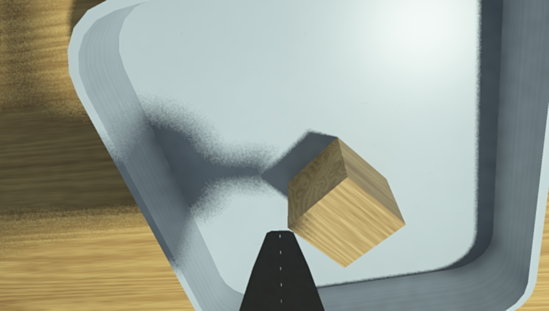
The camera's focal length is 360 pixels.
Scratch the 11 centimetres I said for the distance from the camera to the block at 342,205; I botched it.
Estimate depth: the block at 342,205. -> approx. 14.5 centimetres
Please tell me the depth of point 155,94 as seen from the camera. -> approx. 16.2 centimetres
